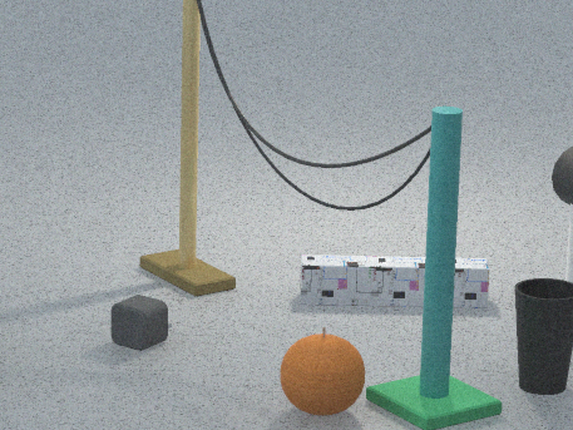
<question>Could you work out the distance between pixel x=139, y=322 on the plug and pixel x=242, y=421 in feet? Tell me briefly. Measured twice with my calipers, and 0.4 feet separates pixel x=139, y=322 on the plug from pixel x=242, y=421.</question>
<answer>As the crow flies, pixel x=139, y=322 on the plug to pixel x=242, y=421 is 0.4 feet.</answer>
